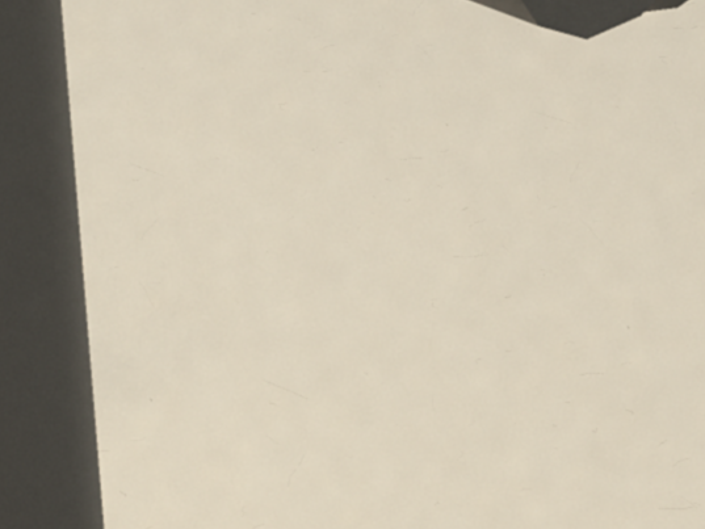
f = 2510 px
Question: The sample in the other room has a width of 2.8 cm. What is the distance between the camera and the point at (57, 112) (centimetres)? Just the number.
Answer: 39.6

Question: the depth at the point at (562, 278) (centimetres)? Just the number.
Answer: 130.4

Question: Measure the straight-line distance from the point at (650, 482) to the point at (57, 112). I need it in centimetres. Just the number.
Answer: 77.2

